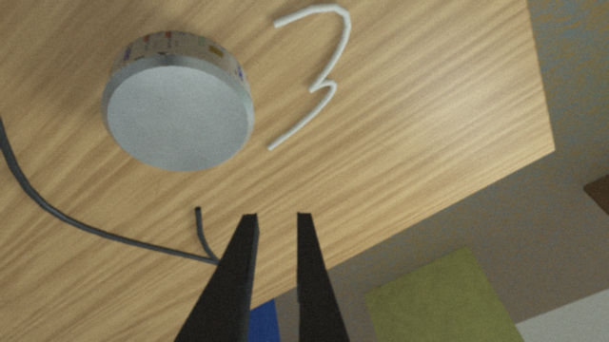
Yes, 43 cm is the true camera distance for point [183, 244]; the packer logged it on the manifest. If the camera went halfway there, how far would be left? 21.5 cm
